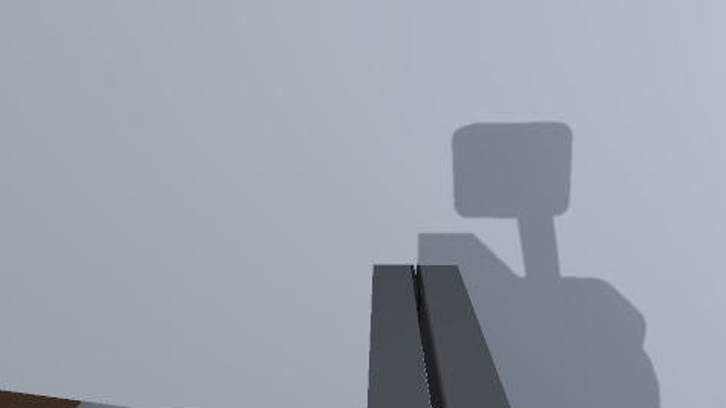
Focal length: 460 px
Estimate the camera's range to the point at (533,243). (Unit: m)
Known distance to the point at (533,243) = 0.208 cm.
About 0.208 meters, going by the photo. Is 0.208 cm a typo?
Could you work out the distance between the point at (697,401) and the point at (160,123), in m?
approx. 0.298 meters
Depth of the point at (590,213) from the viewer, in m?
approx. 0.202 meters
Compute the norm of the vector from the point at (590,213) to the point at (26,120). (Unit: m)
approx. 0.253 meters
